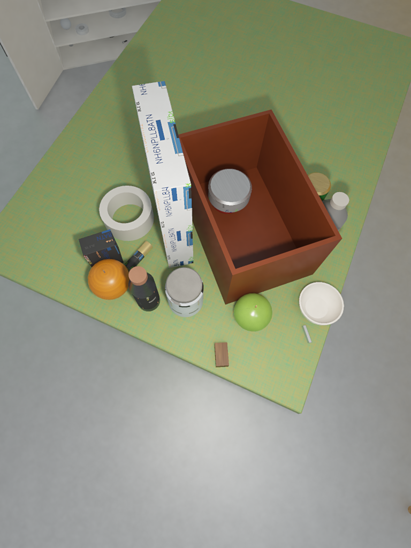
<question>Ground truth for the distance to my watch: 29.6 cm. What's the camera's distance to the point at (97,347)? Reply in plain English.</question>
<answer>Approximately 156.2 cm.</answer>
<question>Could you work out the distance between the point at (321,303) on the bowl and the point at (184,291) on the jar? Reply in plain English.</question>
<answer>Around 29.5 cm, point to point.</answer>
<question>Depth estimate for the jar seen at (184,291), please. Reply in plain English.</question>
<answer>That's 64.6 cm.</answer>
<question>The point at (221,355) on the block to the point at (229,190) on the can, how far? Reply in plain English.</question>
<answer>Approximately 31.6 cm.</answer>
